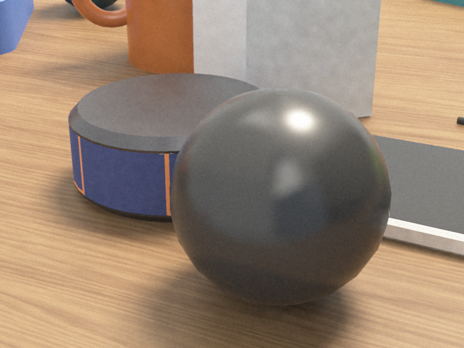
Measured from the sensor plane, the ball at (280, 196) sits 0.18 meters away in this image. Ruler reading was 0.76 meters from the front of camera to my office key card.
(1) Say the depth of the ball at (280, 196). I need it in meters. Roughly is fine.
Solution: 0.18
